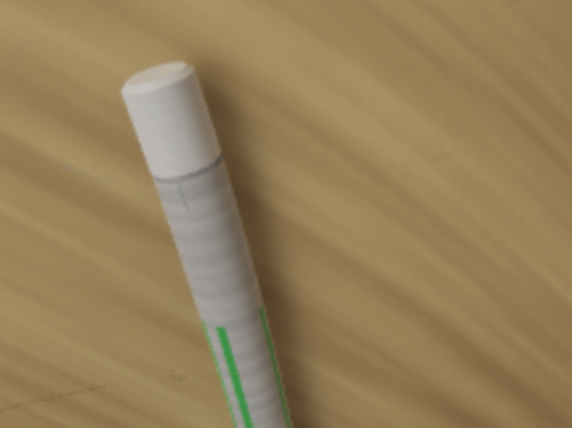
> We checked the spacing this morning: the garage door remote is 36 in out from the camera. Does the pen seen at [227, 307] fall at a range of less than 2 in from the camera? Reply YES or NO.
NO
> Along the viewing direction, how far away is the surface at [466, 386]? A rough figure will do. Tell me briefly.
The depth at the surface at [466, 386] is 5 in.
